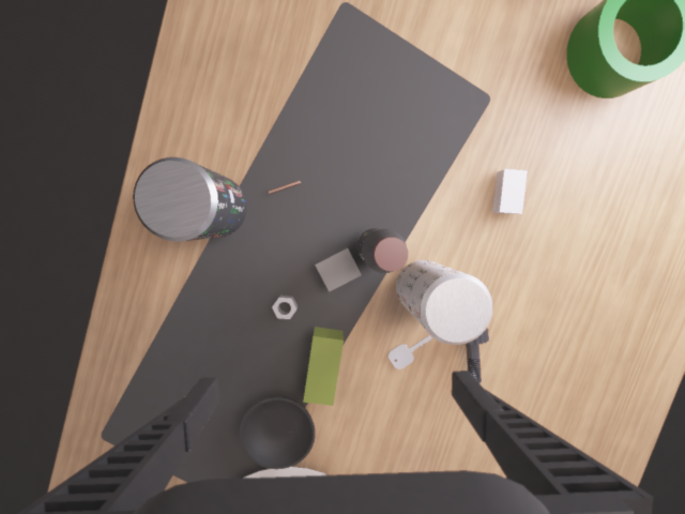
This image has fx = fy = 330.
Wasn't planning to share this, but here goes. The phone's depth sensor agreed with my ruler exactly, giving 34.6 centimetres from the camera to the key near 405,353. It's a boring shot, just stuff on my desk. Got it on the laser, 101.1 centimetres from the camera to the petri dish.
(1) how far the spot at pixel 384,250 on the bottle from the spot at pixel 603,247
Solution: As the crow flies, the spot at pixel 384,250 on the bottle to the spot at pixel 603,247 is 26.5 centimetres.
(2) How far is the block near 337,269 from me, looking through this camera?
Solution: Relative to the camera, the block near 337,269 sits at a depth of 31.5 centimetres.
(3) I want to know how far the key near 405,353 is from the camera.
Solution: The distance between the lens and the key near 405,353 is 34.6 centimetres.
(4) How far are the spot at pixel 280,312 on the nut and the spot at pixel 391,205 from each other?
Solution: From the spot at pixel 280,312 on the nut to the spot at pixel 391,205 it is 15.6 centimetres.
